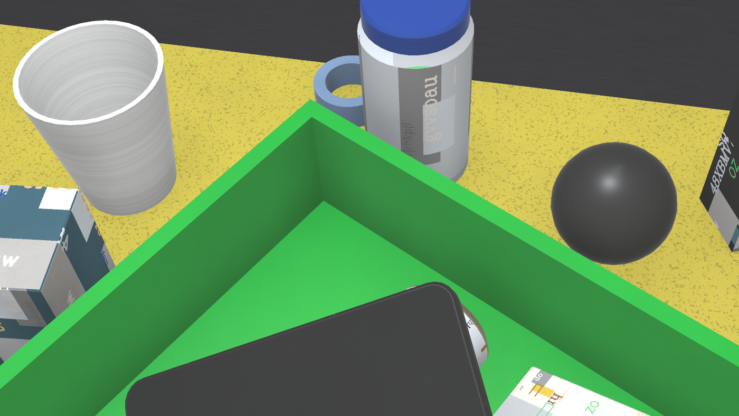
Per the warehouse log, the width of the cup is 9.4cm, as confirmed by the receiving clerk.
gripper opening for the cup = 9.4cm
